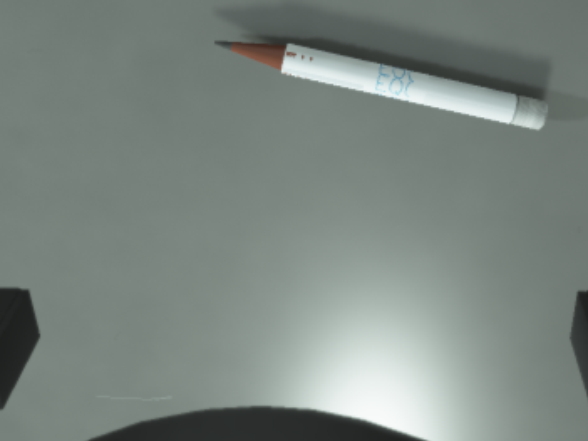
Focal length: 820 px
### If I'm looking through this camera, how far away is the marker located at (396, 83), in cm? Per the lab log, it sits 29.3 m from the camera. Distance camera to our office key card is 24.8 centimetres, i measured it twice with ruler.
That 29.3 m doesn't fit this picture. I'd estimate 29.3 centimetres.

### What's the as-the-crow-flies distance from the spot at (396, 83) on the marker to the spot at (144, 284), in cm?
roughly 15.5 centimetres

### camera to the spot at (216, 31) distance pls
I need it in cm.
It's about 30.1 centimetres away.

